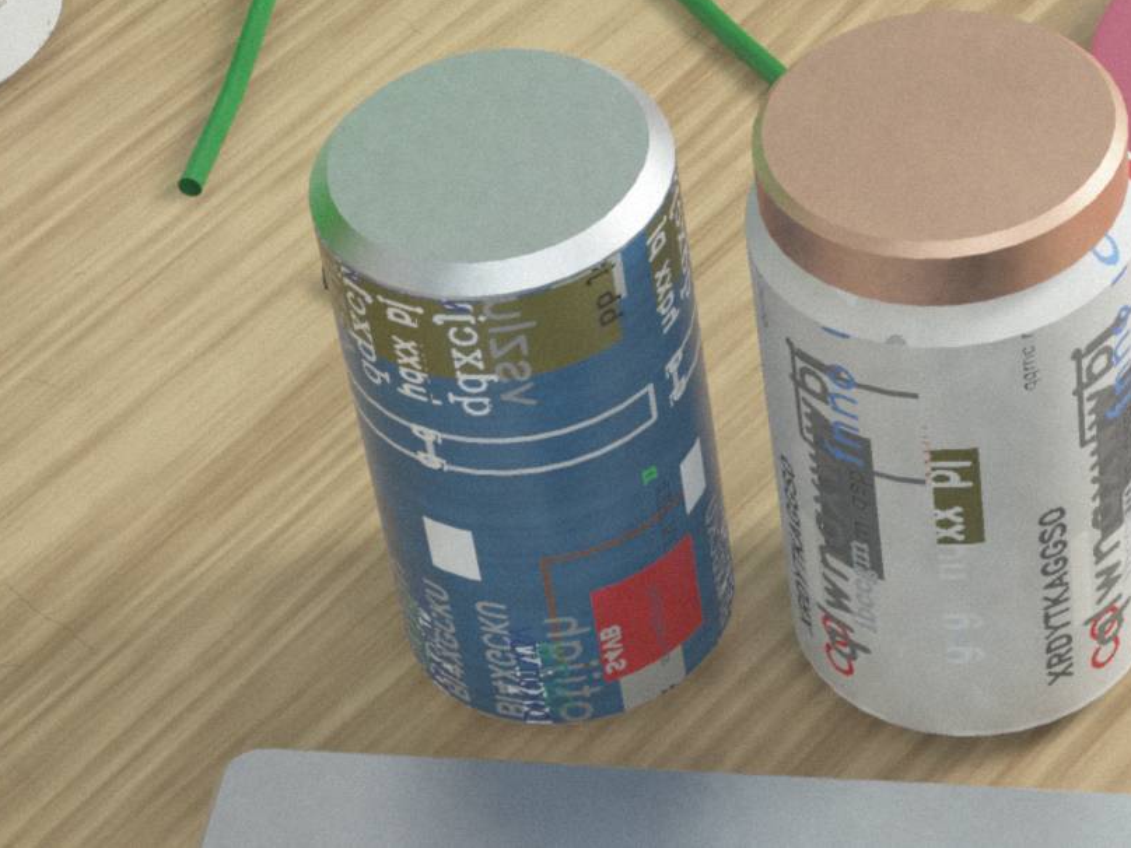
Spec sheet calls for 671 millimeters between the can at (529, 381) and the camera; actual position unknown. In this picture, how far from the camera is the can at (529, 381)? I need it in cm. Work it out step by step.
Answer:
Real span ≈ 6.4 cm
Edges: (360, 426), (701, 348)
Span in the image = √((701 − 360)² + (426 − 348)²) = 350 px
Focal length ≈ 3770 px
Distance = focal length × real span ÷ span in the image = 3770 × 6.4 ÷ 350 = 68.9 cm
